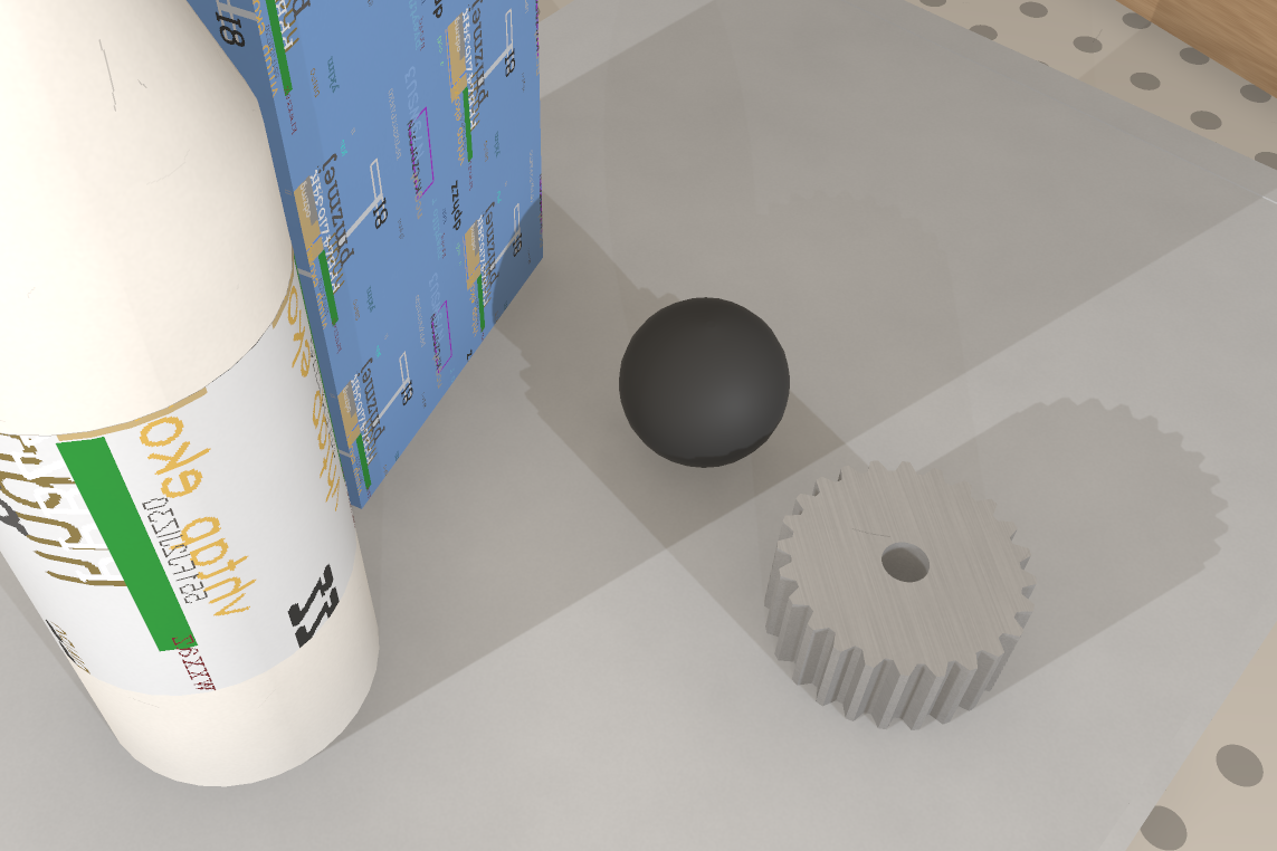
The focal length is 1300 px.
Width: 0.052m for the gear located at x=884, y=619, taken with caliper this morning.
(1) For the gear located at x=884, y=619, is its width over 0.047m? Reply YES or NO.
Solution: YES.
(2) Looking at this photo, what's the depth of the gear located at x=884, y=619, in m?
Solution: 0.261m.
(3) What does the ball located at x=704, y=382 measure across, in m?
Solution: 0.038m.
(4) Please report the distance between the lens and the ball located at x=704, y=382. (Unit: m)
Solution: 0.285m.
